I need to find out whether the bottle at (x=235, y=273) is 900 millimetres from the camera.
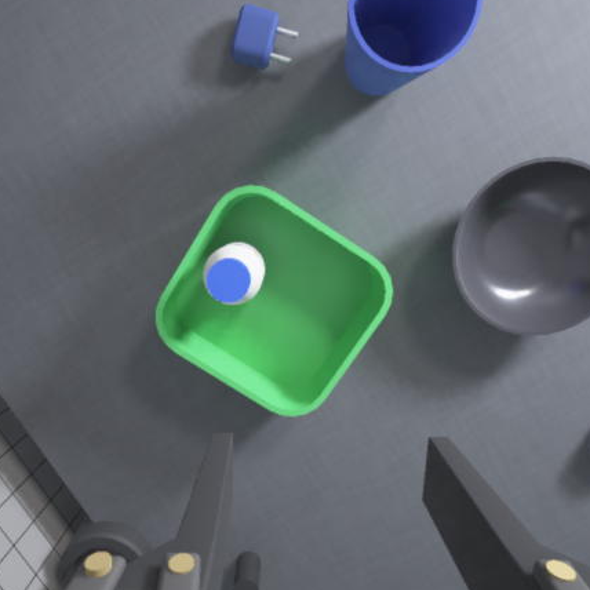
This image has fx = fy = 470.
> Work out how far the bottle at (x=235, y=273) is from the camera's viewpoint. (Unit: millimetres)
316 millimetres.
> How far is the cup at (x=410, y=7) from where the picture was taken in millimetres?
346 millimetres.
